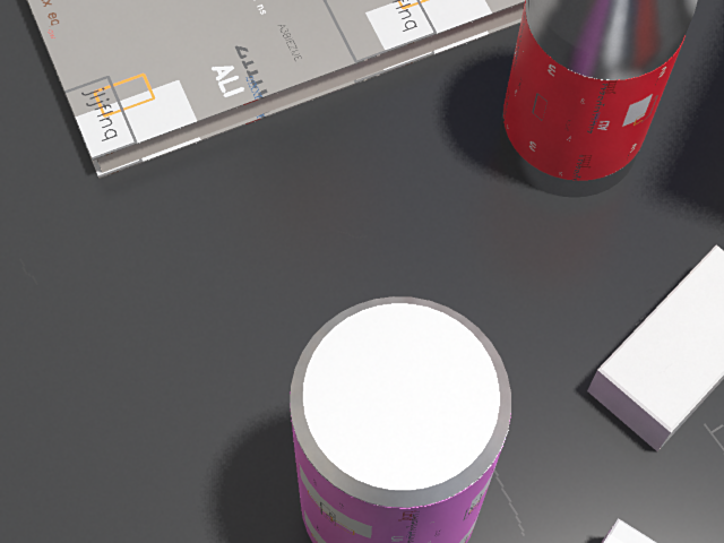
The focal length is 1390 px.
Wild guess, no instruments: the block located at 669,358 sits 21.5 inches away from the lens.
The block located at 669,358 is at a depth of 20.4 inches.
